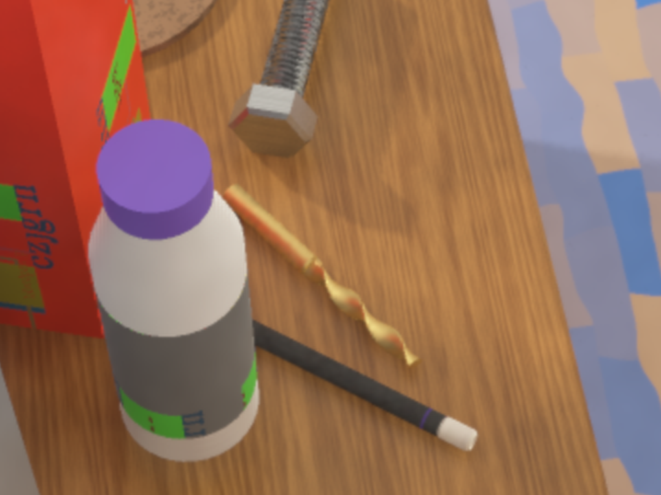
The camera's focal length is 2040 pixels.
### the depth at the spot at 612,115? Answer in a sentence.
The depth of the spot at 612,115 is 147.9 cm.

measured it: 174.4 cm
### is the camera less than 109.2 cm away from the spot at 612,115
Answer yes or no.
No

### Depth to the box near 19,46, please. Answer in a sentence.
Measured from the camera, the box near 19,46 is 63 cm away.

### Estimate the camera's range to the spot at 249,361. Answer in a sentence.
The depth of the spot at 249,361 is 72.3 cm.

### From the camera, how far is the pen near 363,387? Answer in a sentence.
The pen near 363,387 is at a depth of 75.5 cm.

